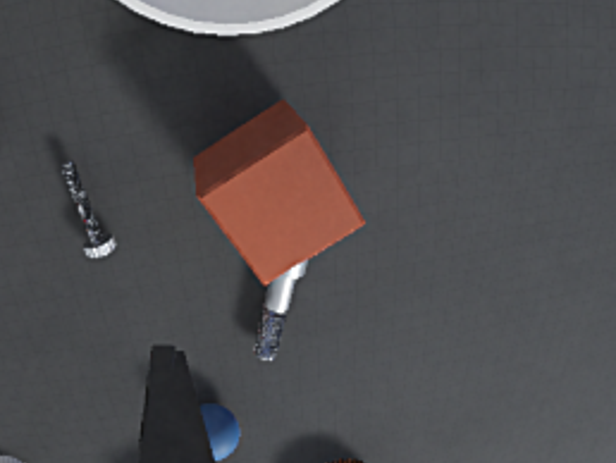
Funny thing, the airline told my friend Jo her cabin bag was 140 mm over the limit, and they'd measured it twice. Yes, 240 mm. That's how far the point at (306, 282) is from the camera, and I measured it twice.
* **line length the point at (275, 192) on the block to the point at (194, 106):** 53 mm
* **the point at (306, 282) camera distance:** 240 mm
